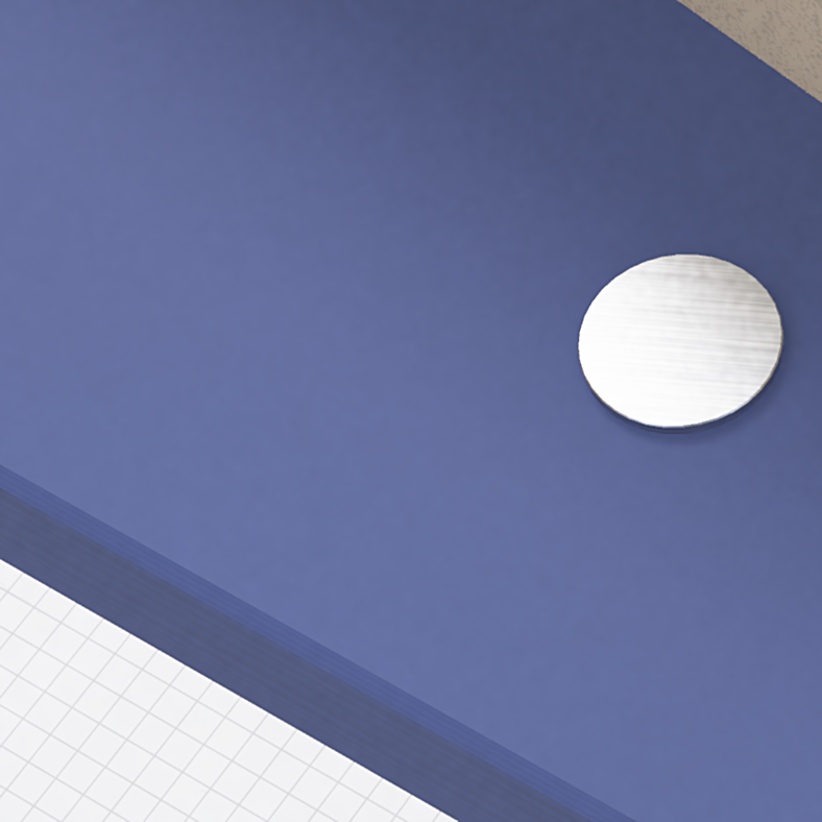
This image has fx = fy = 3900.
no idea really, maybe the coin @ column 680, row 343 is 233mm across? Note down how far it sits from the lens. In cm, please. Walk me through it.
Actual size ≈ 2.6 cm
Endpoints: (579, 358), (781, 329)
Apparent size = √((781 - 579)² + (358 - 329)²) = 204 px
Depth = focal length · actual size / apparent size = 3900 · 2.6 / 204 = 49.7 cm
